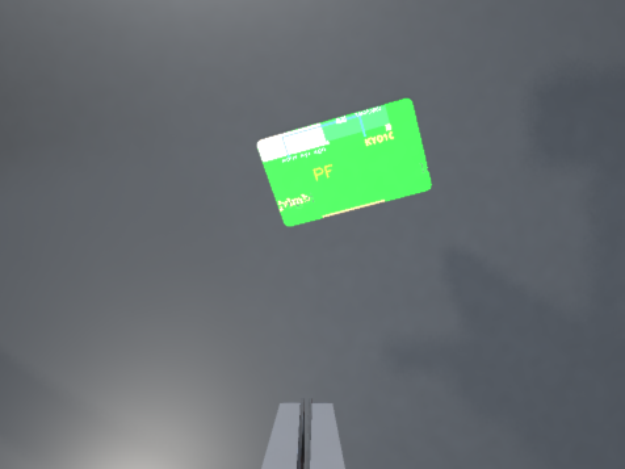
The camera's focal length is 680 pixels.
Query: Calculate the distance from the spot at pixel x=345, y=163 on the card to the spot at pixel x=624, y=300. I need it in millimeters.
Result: It's about 193 millimeters.
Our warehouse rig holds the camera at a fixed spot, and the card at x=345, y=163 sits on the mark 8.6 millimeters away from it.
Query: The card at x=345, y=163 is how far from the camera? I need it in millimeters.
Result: About 377 millimeters, going by the photo. Is 8.6 millimeters a typo?
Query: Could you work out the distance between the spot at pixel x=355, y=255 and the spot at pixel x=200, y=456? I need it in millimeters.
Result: The distance is about 196 millimeters.
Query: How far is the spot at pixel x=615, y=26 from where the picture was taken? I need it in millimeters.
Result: 342 millimeters from the camera.
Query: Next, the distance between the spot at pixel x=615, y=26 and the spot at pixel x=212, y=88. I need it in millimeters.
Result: My estimate is 206 millimeters.
